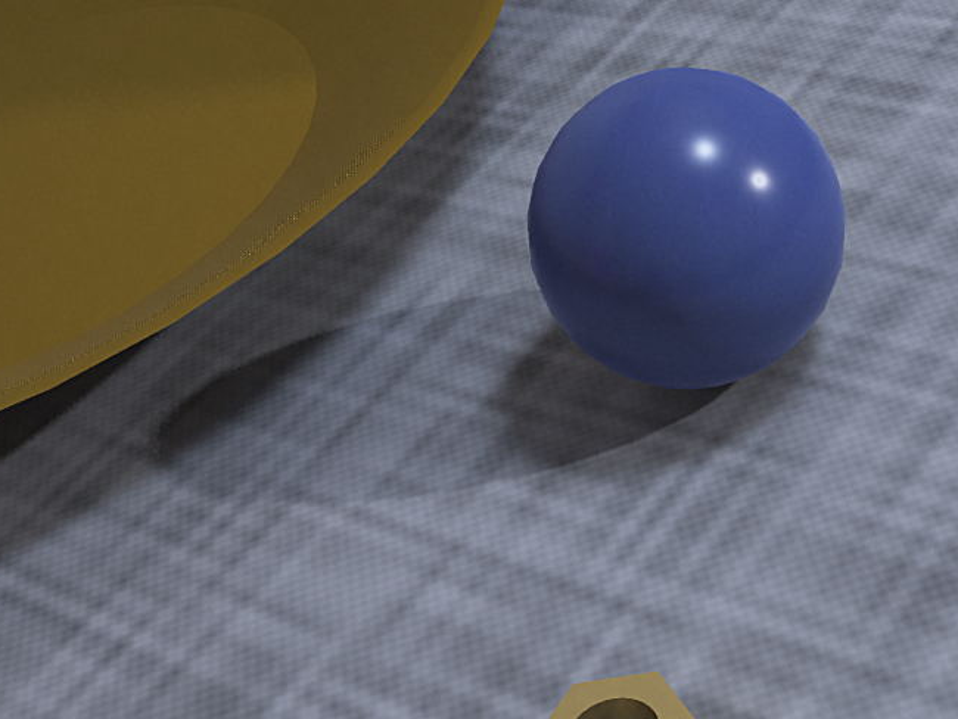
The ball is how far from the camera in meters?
0.213

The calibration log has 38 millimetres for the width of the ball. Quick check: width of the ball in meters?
0.038

